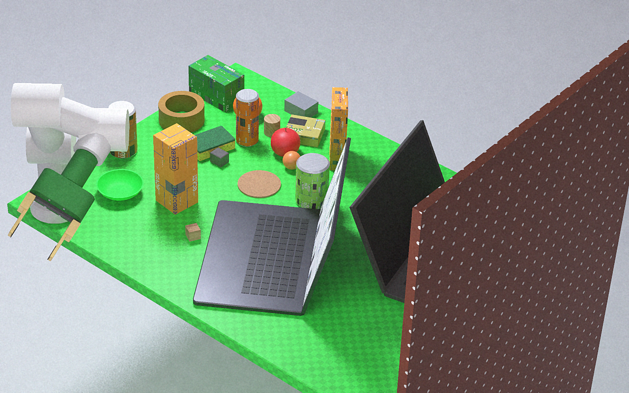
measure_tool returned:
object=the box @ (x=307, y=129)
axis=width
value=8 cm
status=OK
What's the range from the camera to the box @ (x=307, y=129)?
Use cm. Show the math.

True span = 8.0 cm (as stated)
Opposite edges: (290, 128), (322, 133)
Span in pixels = √((322 − 290)² + (133 − 128)²) = 32 px
Focal length ≈ 1650 px
Depth = focal length × true span / span in pixels = 1650 × 8.0 / 32 = 412.5 cm
